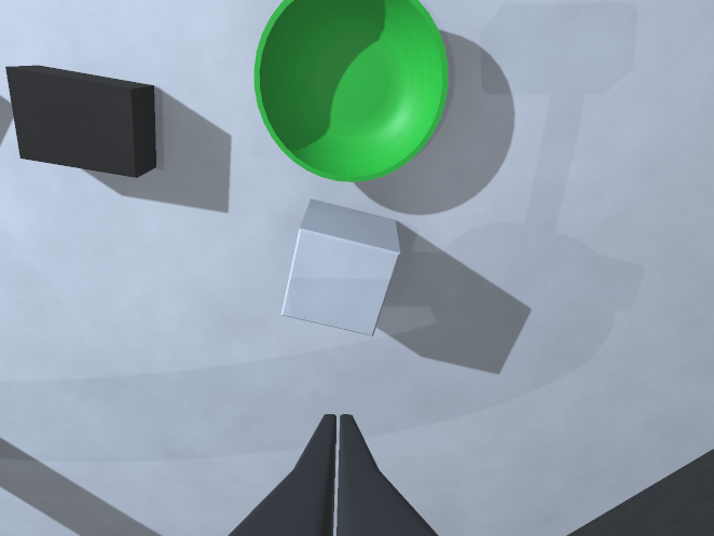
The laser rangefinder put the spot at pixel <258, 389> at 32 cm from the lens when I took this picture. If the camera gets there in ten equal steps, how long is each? 3.2 cm.
